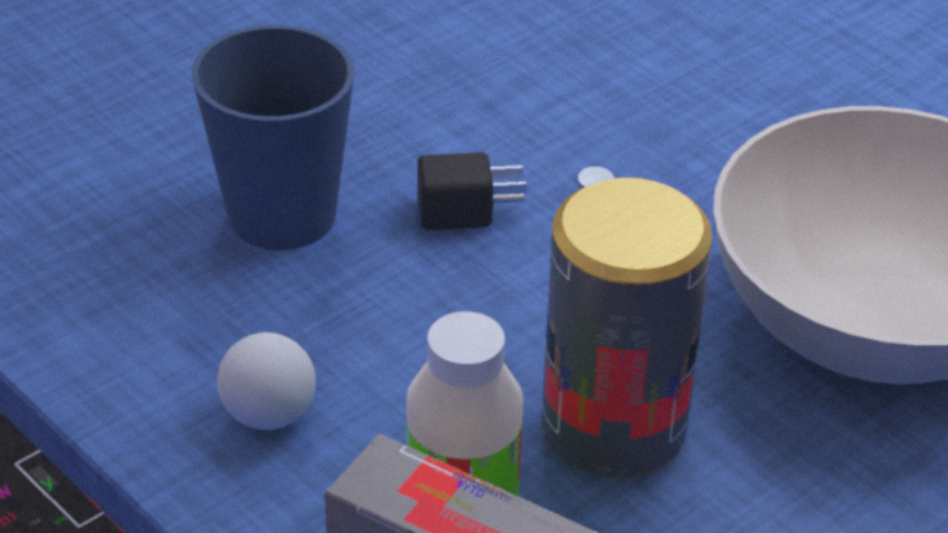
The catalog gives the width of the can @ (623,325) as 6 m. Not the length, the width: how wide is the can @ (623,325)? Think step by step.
6 m can't be right, so I'll go by the picture.
Depth ≈ 88.1 cm
Opposite edges: (547, 323), (699, 332)
Apparent size = √((699 − 547)² + (332 − 323)²) = 152 px
Focal length ≈ 2100 px
Physical size = depth × apparent size ÷ focal length = 88.1 × 152 ÷ 2100 = 6.4 cm
